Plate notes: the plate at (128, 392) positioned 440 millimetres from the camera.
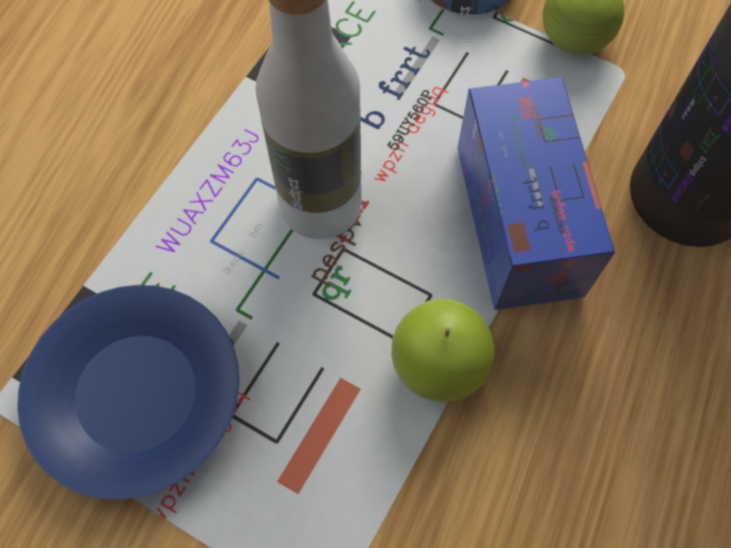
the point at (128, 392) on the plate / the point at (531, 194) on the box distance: 242 millimetres
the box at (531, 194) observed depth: 421 millimetres
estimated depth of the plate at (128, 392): 440 millimetres
